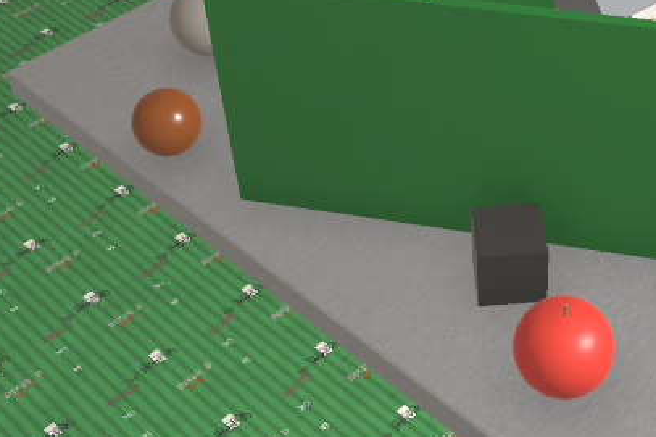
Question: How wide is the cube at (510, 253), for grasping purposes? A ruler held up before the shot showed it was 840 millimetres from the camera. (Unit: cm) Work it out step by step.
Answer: Distance ≈ 84.0 cm (from the question)
Edge pixels: (472, 257), (546, 251)
Size in the image = √((546 - 472)² + (257 - 251)²) = 74 px
Focal length ≈ 1180 px
True size = distance · size in the image / focal length = 84.0 · 74 / 1180 = 5.3 cm
